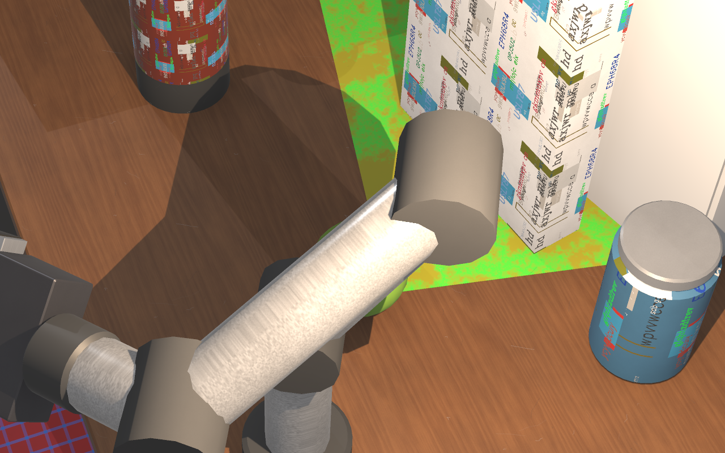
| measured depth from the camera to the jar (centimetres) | 128 |
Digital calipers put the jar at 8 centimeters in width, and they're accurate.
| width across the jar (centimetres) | 8 |
